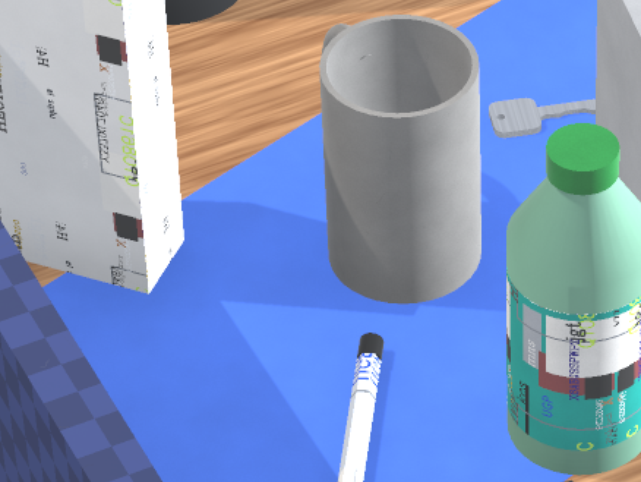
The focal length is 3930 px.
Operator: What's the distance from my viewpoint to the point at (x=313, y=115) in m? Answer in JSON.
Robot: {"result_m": 1.86}
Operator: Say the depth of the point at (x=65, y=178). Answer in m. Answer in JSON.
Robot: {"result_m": 1.75}
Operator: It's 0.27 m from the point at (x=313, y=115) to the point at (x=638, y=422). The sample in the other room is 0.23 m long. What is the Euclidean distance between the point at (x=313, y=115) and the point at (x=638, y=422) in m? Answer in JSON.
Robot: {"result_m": 0.27}
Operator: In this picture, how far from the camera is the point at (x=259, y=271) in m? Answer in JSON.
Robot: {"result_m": 1.78}
